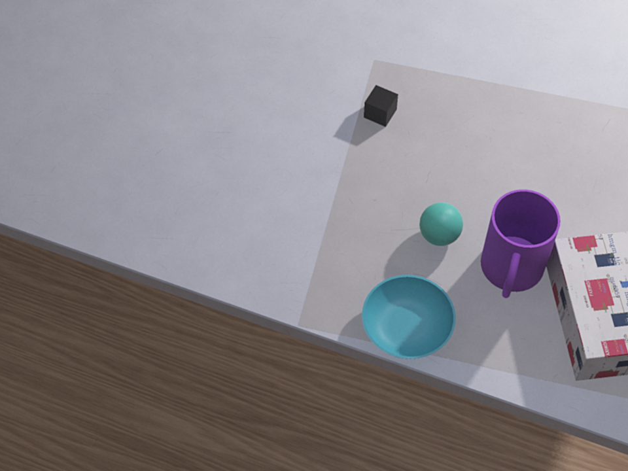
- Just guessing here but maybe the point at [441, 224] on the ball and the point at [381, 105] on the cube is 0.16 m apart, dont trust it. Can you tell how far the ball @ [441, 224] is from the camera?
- Around 1.43 m.
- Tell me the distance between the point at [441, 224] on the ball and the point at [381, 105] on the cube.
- Around 0.22 m.
